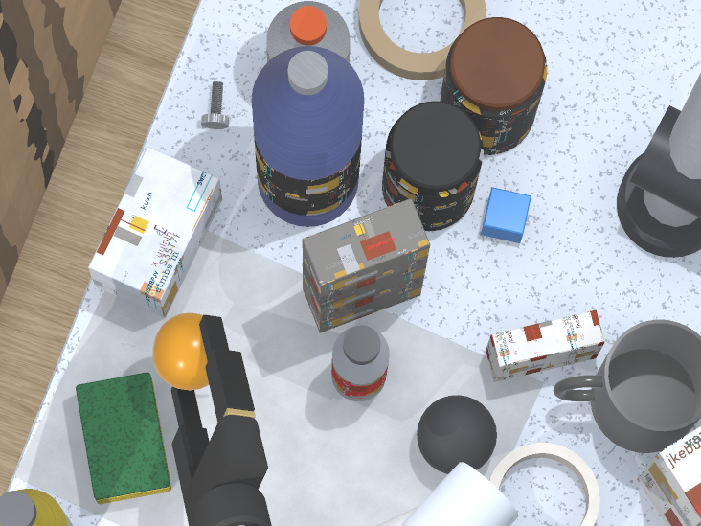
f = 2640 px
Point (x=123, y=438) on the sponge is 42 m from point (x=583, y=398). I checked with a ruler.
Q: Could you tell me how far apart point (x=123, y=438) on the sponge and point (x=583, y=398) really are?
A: 42 m can't be right. It looks like about 0.39 m.
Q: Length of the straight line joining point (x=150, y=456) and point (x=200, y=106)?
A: 0.32 m
